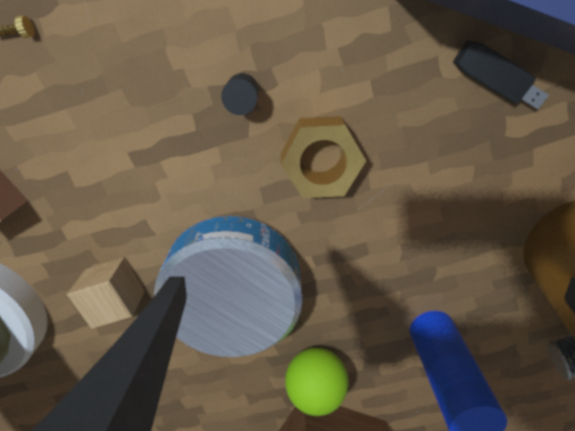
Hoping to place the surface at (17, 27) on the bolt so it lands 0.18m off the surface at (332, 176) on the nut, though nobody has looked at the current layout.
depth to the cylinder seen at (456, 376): 0.236m.
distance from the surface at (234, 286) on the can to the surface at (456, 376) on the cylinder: 0.135m.
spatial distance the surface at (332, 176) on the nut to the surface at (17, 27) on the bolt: 0.169m.
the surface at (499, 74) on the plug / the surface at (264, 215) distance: 0.146m.
